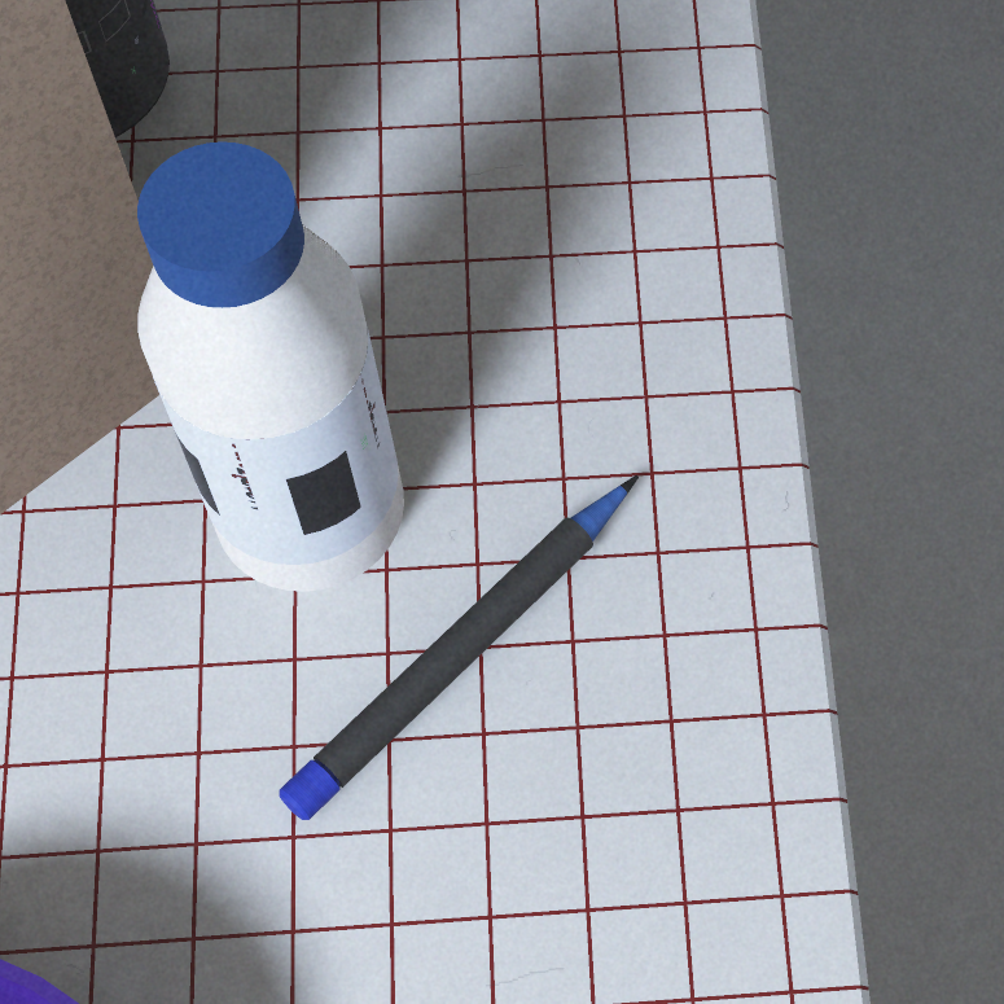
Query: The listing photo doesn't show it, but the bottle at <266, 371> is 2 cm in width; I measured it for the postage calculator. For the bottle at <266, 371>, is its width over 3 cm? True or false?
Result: false
